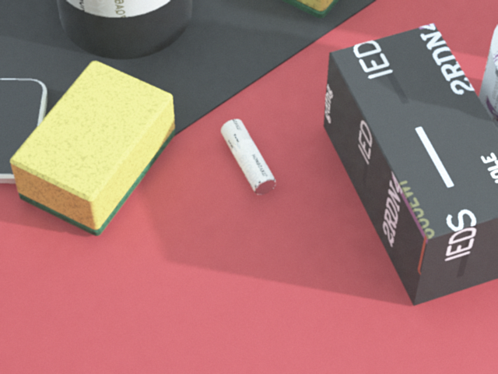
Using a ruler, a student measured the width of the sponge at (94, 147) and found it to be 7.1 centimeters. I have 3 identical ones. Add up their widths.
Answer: 21.3 centimeters.
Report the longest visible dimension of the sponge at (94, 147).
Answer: 10.1 centimeters.
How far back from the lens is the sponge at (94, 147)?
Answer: 76.6 centimeters.
